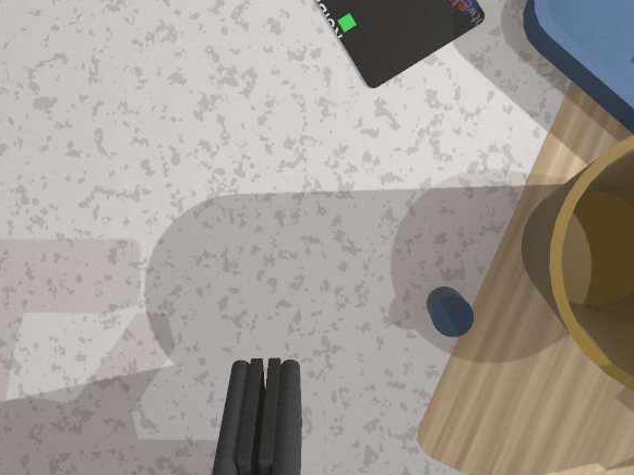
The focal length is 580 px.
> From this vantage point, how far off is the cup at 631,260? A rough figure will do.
Approximately 0.22 meters
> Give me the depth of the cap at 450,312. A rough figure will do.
Approximately 0.21 meters
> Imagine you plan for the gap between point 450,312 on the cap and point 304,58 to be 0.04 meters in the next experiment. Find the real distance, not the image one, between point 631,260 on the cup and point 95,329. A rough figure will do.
Approximately 0.22 meters
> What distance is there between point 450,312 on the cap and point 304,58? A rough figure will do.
Approximately 0.12 meters
